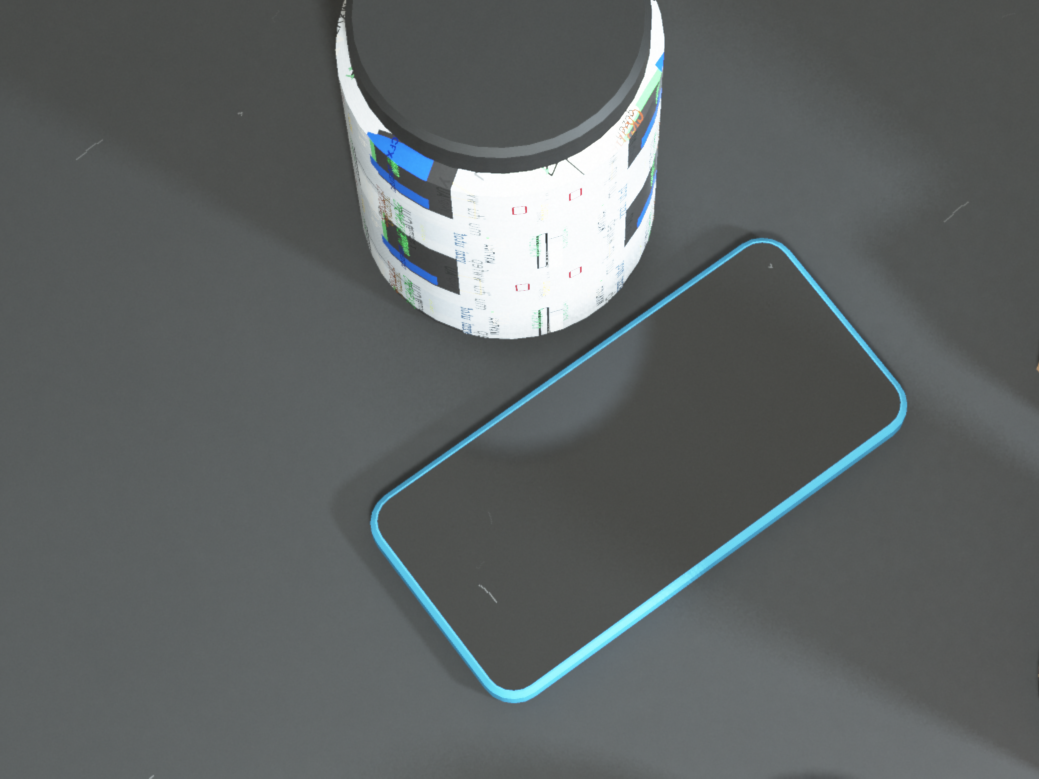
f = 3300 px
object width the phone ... 7 cm
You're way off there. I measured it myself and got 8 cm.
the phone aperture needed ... 8 cm
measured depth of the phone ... 105 cm
